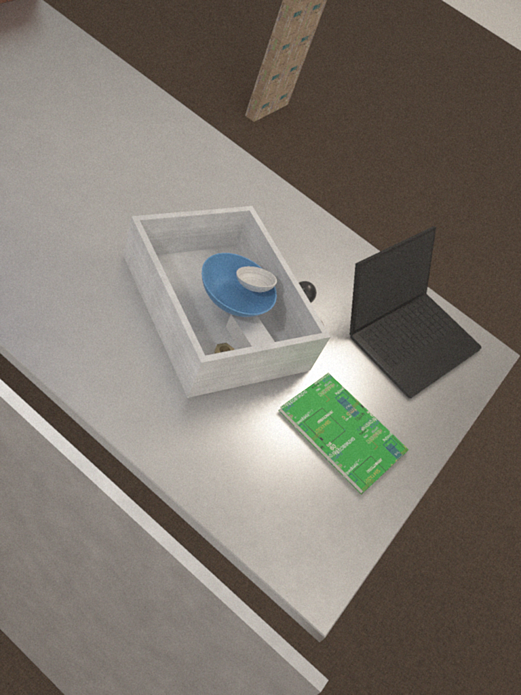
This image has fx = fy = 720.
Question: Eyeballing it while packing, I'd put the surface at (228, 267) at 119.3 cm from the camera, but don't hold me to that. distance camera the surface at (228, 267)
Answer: ~160.9 cm

